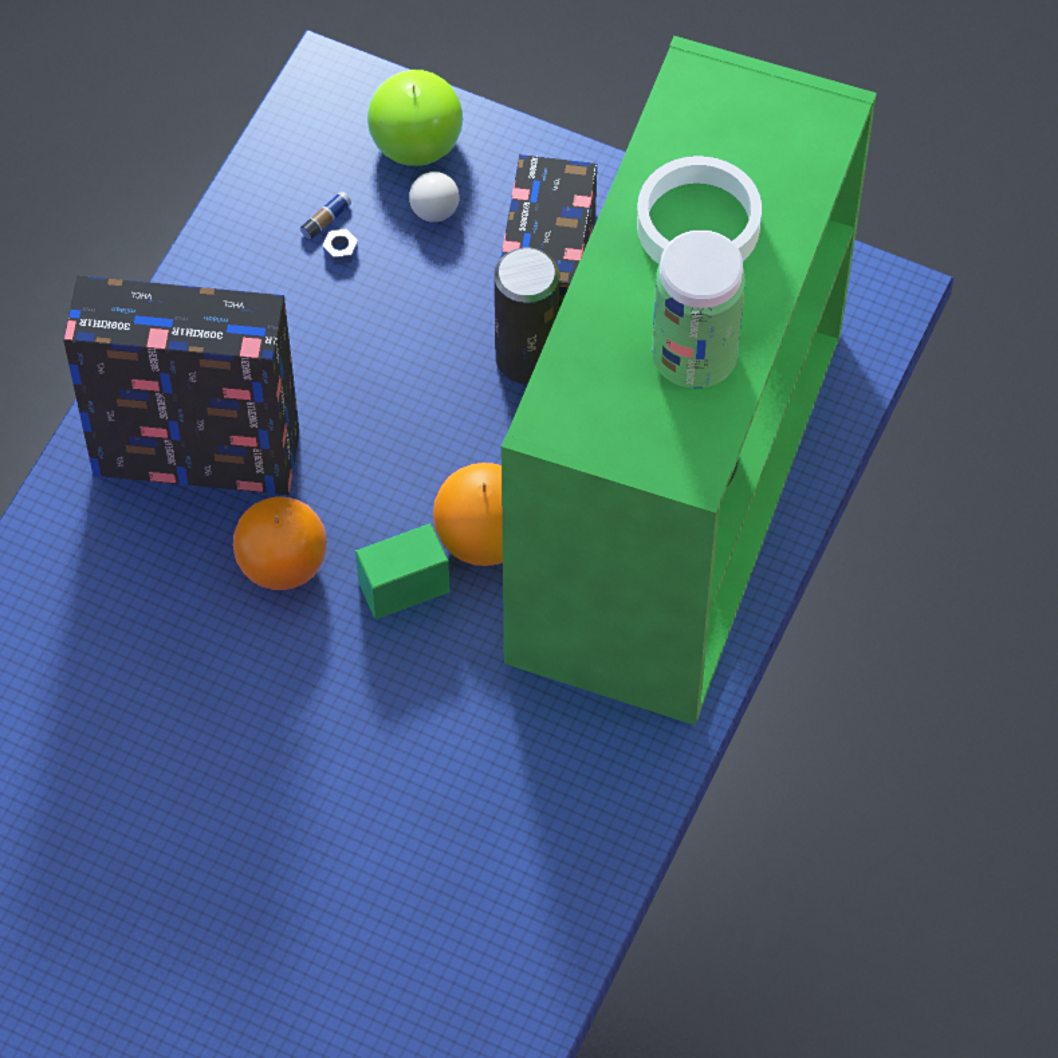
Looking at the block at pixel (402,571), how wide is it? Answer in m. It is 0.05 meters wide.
0.05 meters wide.
